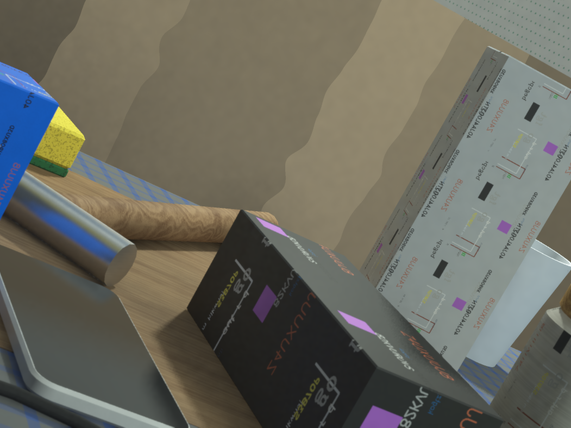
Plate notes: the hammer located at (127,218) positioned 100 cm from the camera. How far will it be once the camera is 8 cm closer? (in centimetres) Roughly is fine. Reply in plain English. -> Going by the figure you gave, it's 92 cm.
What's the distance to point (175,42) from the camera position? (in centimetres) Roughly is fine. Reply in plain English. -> 154 cm.
